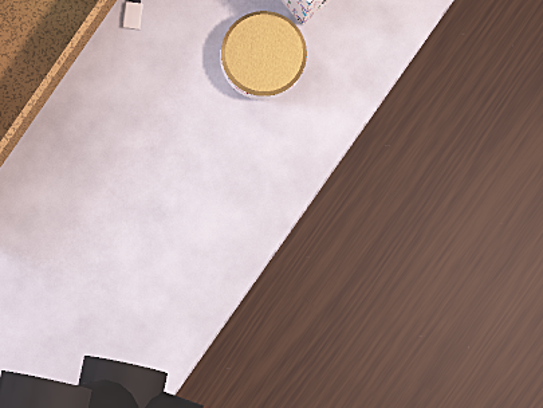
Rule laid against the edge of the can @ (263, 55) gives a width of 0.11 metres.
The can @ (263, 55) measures 0.11 metres across.
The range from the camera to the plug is 3.62 metres.
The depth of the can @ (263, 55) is 3.58 metres.
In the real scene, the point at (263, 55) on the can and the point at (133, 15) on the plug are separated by 0.18 metres, point to point.
